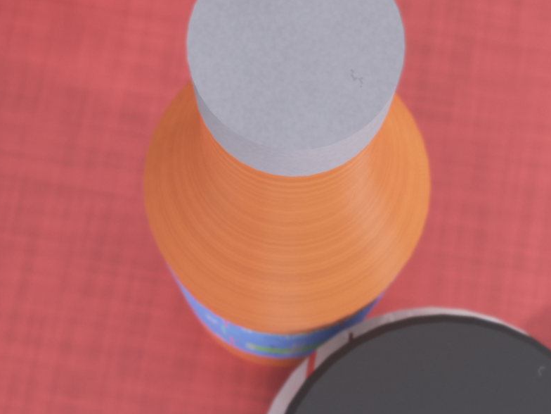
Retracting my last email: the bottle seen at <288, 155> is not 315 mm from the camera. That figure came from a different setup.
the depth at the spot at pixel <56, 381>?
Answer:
397 mm.
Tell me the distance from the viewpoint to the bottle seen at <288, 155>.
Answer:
That's 177 mm.
